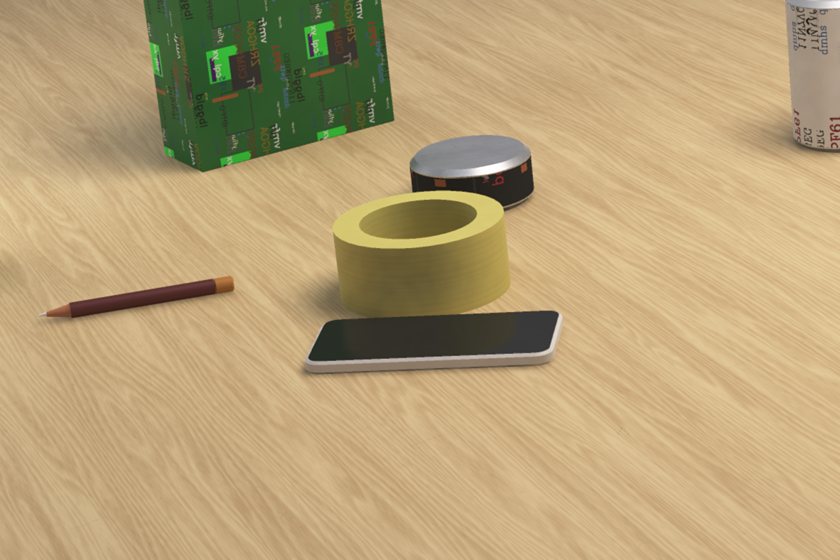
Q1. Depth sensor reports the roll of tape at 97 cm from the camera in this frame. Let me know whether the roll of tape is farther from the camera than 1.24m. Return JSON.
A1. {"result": false}

